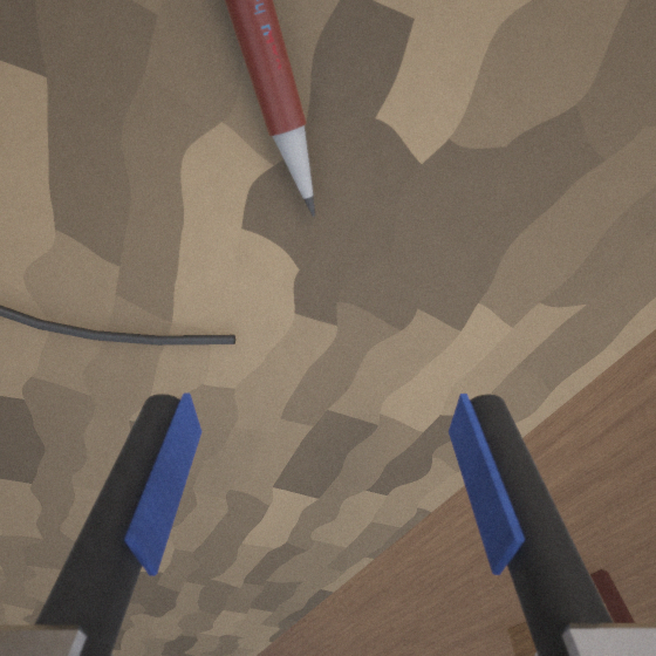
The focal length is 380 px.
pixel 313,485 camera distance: 0.241 m.
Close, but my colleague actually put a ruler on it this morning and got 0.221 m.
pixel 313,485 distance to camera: 0.221 m.
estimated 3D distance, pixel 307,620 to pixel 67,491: 2.273 m.
